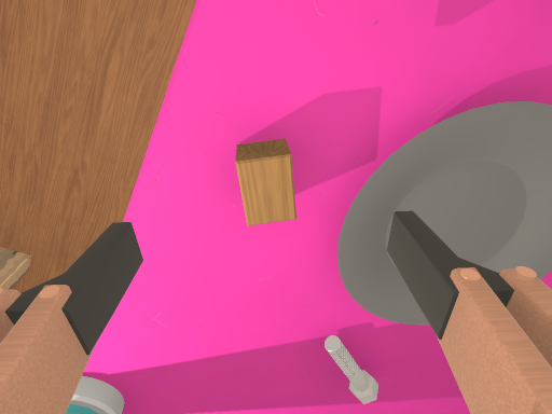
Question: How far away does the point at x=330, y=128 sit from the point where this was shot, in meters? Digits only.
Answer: 0.184

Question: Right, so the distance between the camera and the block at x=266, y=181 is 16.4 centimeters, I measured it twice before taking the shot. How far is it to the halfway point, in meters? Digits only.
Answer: 0.082

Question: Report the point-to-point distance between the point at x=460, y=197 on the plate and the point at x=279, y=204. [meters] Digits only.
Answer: 0.137

